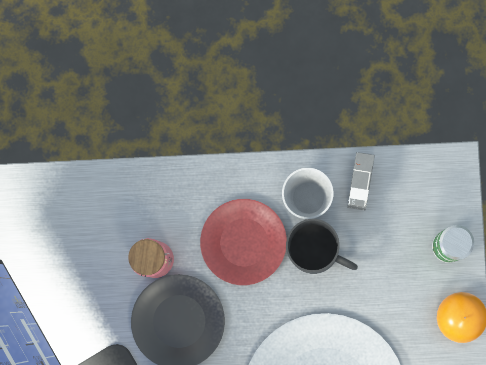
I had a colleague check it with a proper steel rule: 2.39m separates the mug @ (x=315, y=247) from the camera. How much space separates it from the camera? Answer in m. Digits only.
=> 2.39
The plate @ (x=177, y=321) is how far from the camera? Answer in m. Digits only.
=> 2.38
